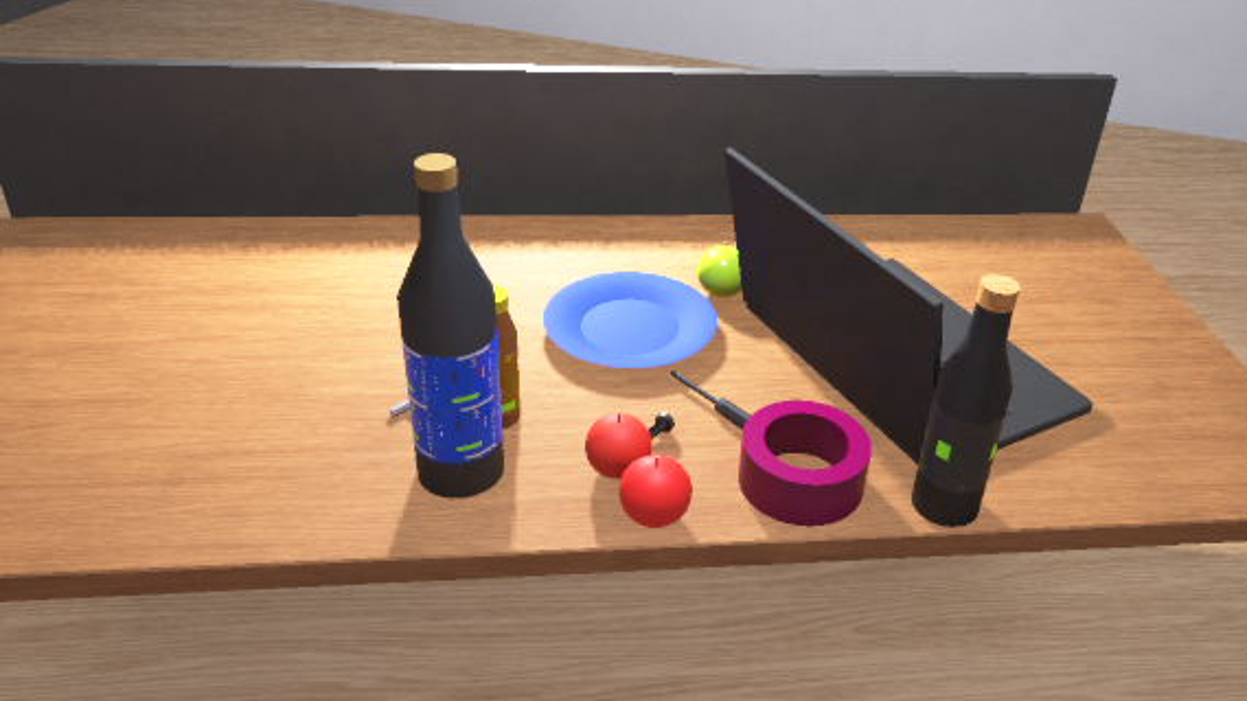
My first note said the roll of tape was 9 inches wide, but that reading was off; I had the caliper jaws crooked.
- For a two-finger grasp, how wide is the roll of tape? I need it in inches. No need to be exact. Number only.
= 4
